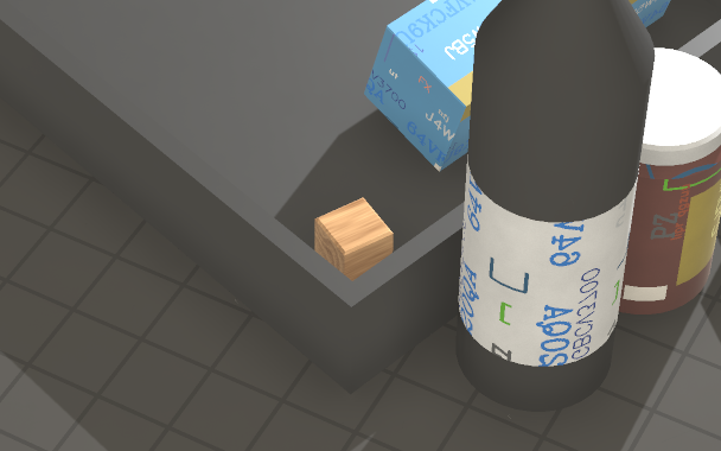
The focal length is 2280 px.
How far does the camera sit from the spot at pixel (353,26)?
1.455 metres
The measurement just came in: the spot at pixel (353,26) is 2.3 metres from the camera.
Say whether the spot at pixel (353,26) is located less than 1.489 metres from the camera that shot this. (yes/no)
No
